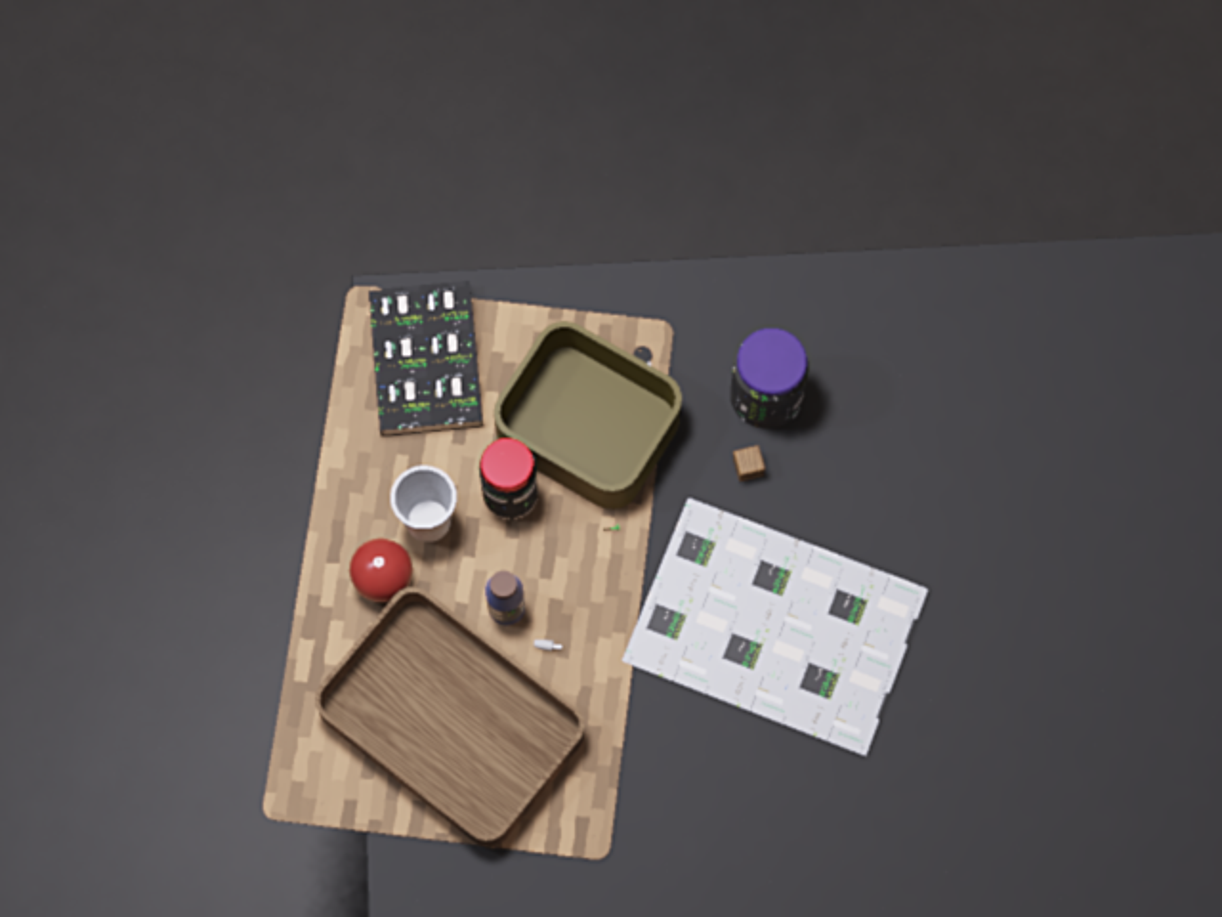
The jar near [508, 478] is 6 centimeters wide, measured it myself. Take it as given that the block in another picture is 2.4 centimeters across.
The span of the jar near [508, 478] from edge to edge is 6 centimeters.
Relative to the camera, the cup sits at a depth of 296 centimeters.
